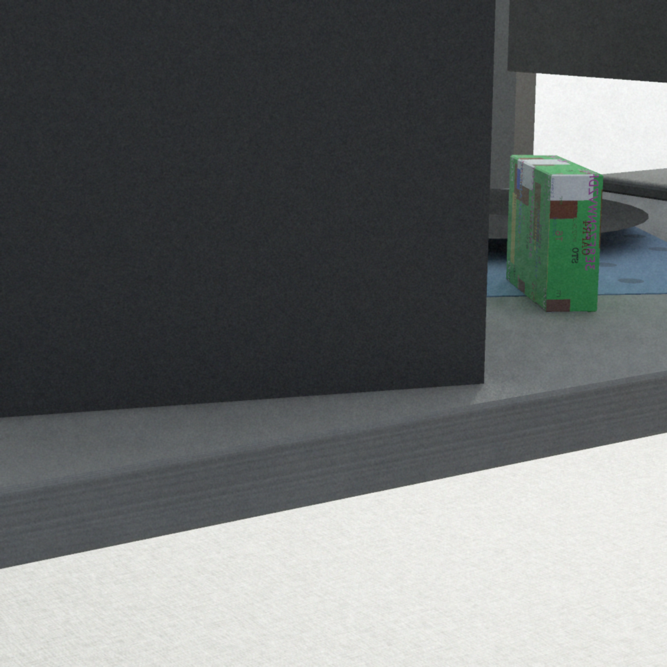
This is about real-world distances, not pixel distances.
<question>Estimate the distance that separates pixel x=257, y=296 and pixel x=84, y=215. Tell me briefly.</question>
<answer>The distance is about 3 in.</answer>
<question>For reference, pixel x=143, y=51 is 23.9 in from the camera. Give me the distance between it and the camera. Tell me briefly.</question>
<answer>23.9 in, going by the figure you gave.</answer>
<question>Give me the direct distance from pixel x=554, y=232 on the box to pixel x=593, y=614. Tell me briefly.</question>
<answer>58.7 in</answer>
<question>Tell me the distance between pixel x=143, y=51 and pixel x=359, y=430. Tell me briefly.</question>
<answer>6.6 in</answer>
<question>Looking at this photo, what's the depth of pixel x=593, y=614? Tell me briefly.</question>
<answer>87.3 in.</answer>
